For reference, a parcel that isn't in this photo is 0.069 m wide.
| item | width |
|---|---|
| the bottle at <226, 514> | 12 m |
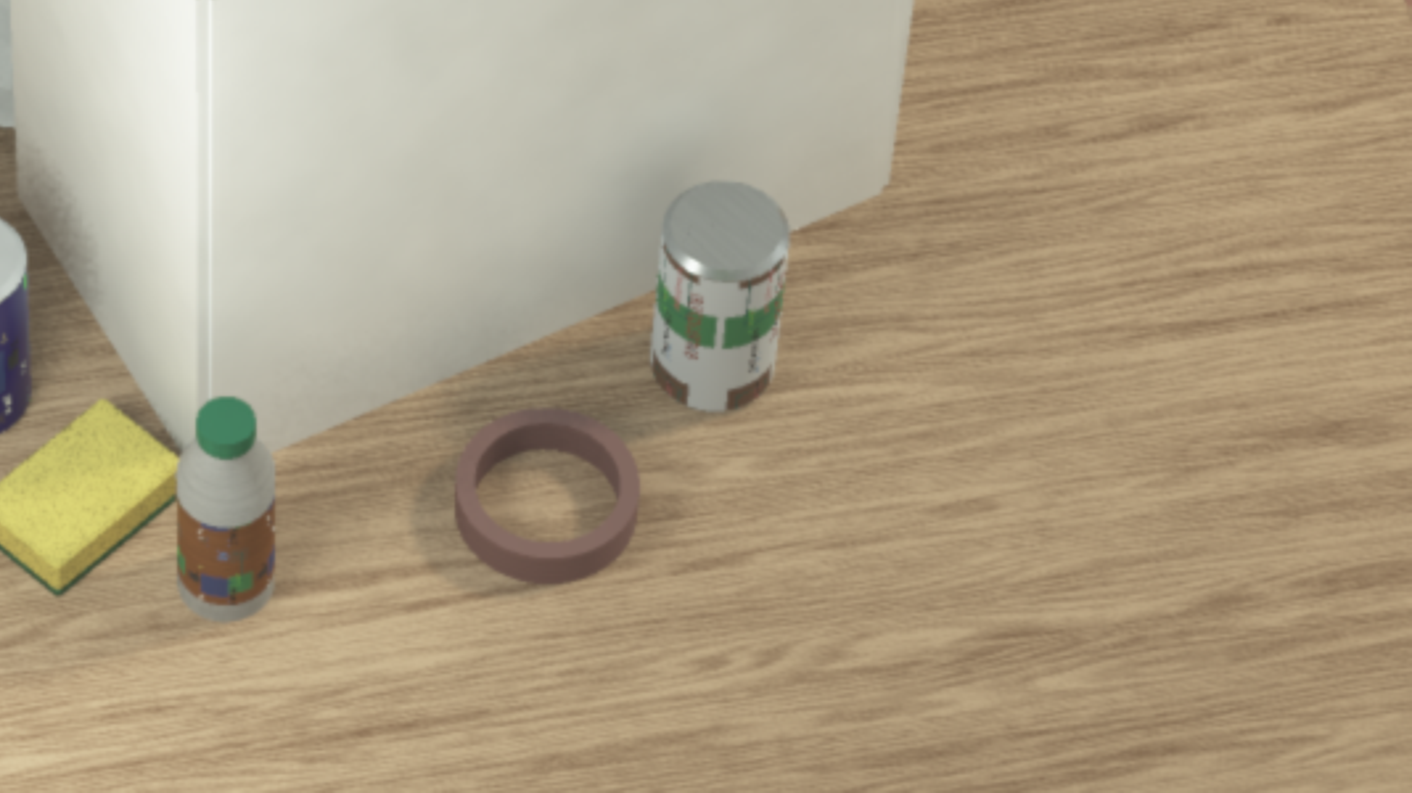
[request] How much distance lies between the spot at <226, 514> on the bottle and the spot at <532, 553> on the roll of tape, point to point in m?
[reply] about 0.18 m
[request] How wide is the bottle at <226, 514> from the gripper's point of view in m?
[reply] I think there's been a mix-up: it looks like 0.05 m, not 12 m.
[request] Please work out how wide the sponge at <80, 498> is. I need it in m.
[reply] about 0.07 m
